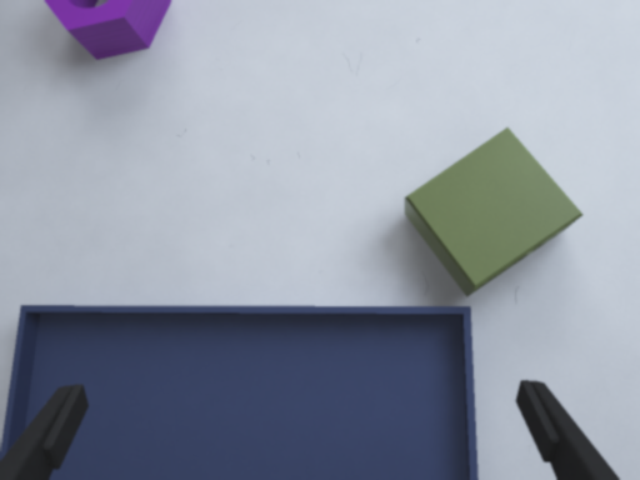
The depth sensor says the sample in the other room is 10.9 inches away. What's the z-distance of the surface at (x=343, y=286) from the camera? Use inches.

7.2

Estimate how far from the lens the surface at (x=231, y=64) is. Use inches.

8.2

